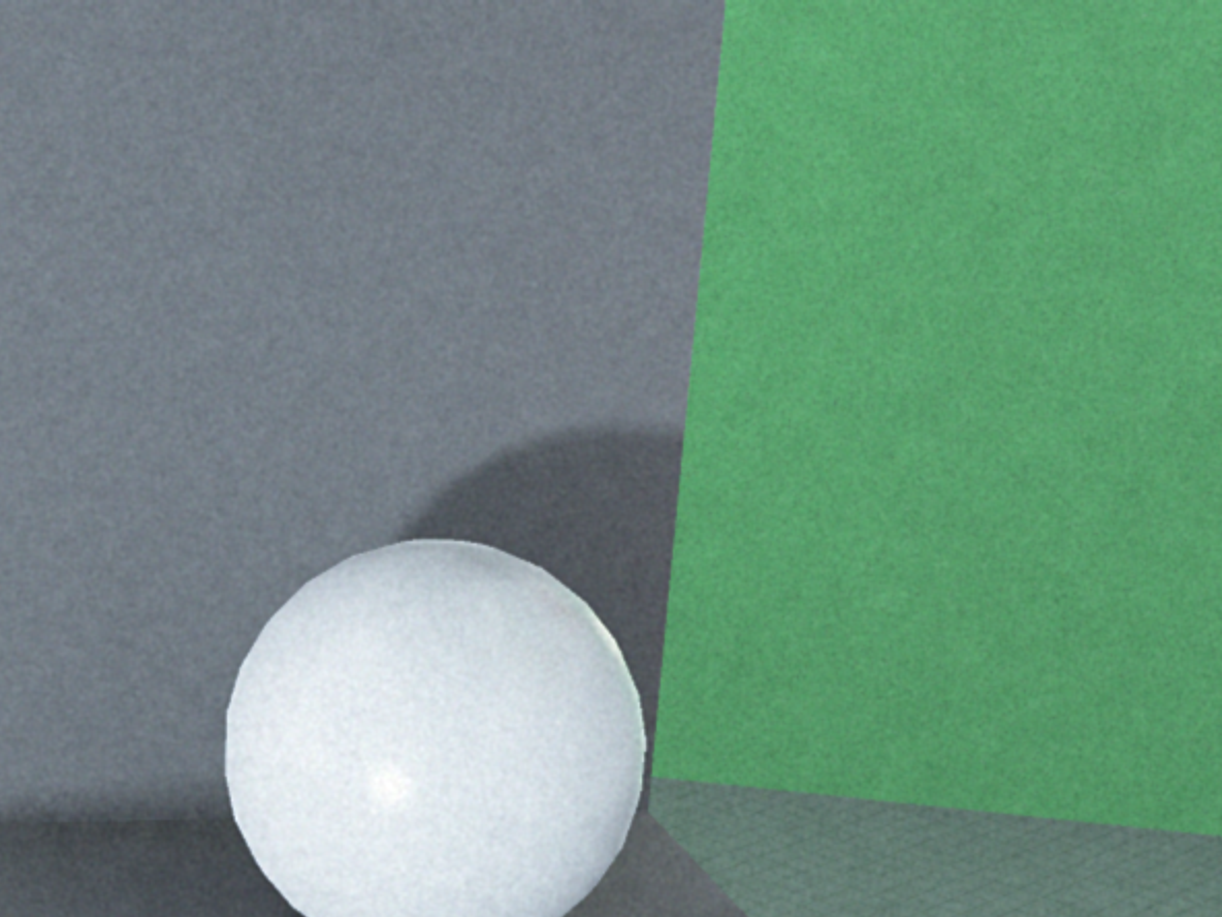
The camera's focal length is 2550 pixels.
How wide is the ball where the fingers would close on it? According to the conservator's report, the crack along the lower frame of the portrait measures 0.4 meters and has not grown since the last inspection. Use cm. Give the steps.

Distance from the camera ≈ 33.3 cm
Opposite edges: (286, 898), (583, 601)
Size in the image = √((583 - 286)² + (898 - 601)²) = 420 px
Actual size = distance from the camera · size in the image / focal length = 33.3 · 420 / 2550 = 5.5 cm
